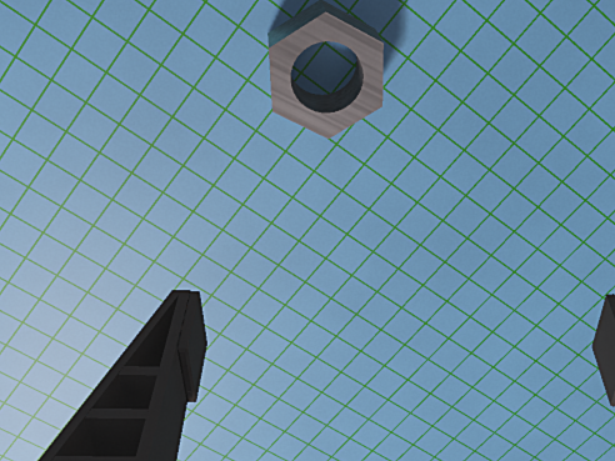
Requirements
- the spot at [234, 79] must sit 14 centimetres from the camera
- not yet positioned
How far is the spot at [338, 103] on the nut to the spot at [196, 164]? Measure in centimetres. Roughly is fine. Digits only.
5
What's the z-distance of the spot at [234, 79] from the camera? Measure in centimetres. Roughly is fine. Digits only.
25
